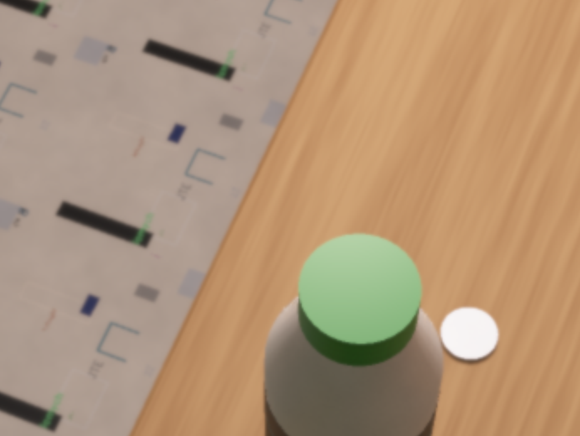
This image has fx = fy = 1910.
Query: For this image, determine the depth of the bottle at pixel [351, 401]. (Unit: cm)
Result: 48.1 centimeters.
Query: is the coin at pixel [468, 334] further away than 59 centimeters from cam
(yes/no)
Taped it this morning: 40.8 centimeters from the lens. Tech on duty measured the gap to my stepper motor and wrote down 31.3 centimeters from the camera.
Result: No.
